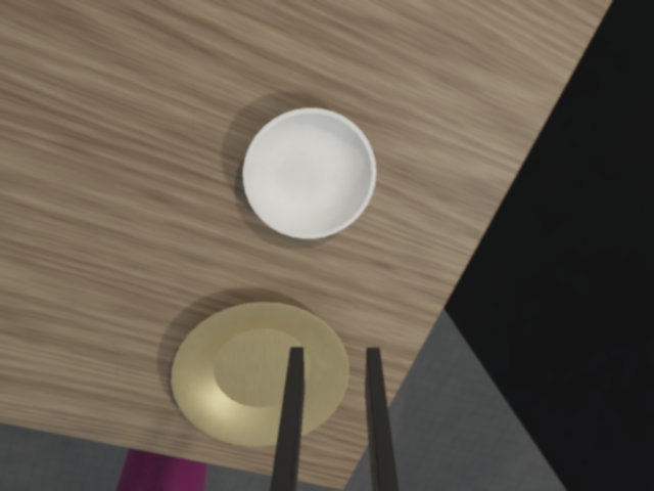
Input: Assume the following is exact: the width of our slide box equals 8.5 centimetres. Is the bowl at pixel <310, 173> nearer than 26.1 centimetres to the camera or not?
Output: no
